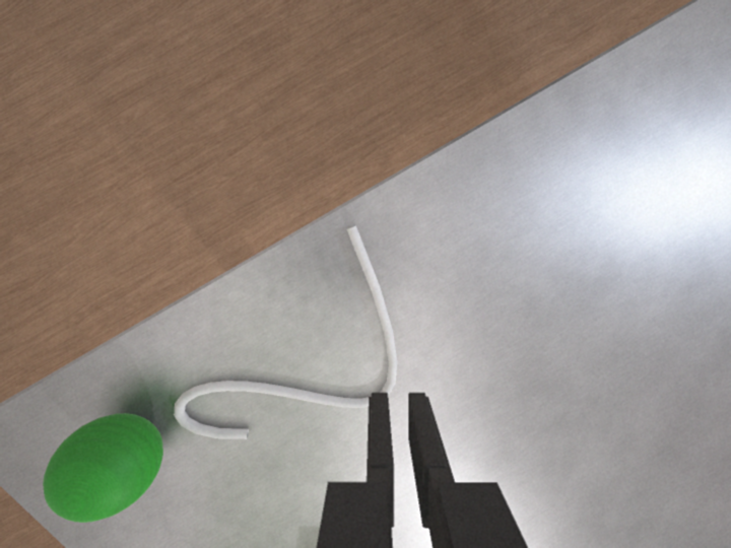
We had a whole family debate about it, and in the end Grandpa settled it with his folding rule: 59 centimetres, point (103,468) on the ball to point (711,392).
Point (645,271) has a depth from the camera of 32 centimetres.
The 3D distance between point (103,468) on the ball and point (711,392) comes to 59 centimetres.
